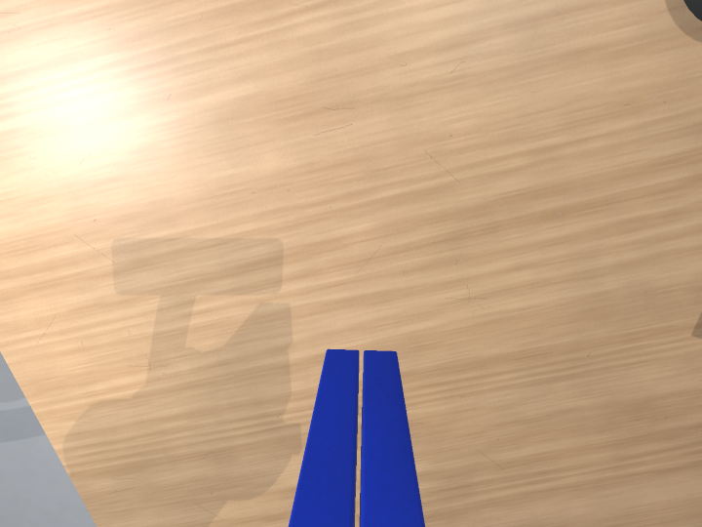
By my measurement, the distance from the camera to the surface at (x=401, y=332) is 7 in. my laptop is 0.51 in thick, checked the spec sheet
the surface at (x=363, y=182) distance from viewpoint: 6.2 in
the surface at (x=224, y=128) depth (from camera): 6 in
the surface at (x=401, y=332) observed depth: 7 in
